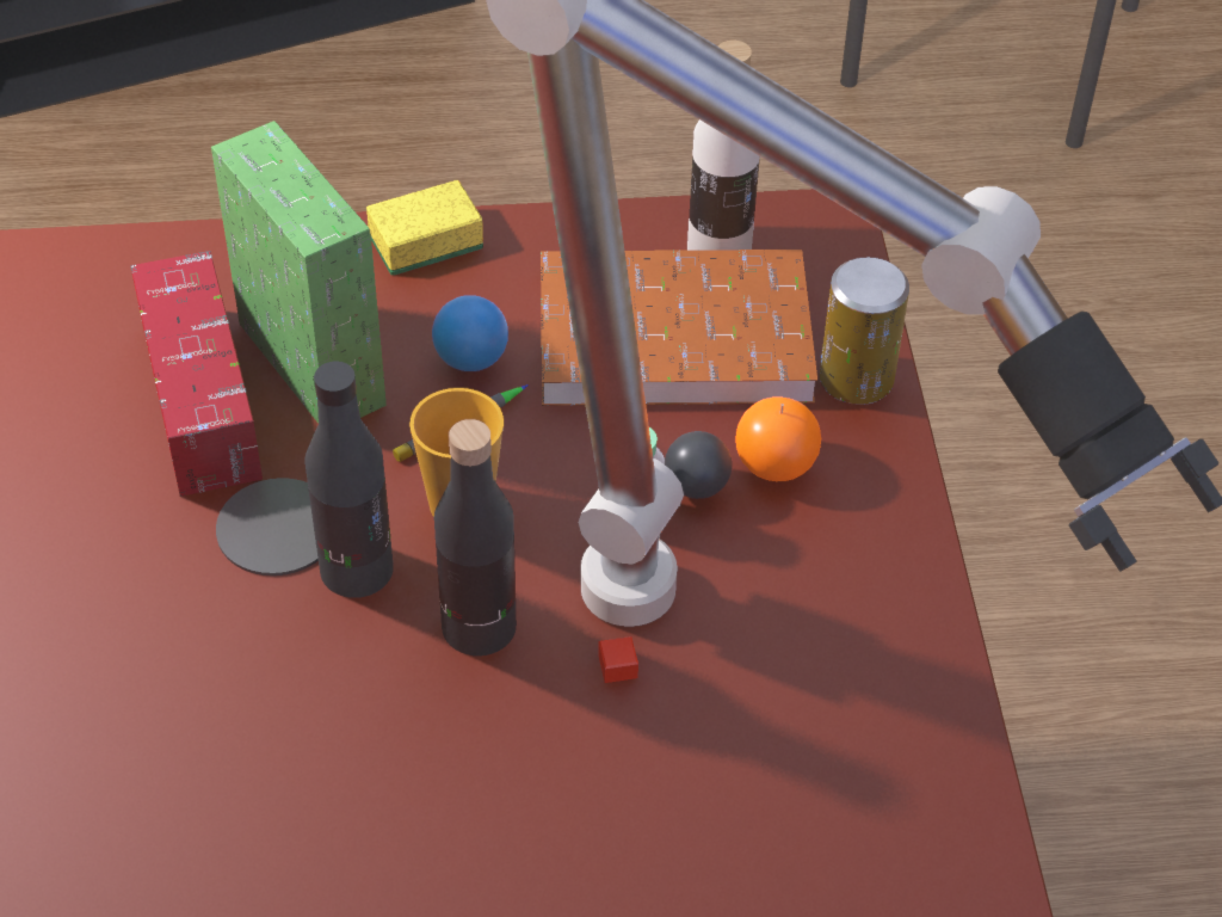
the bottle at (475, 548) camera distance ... 1.64 m
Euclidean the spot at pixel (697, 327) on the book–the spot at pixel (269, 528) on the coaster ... 0.42 m
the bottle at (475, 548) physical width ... 0.06 m
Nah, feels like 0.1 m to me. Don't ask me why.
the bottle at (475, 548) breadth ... 0.06 m
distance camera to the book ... 1.94 m
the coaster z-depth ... 1.82 m
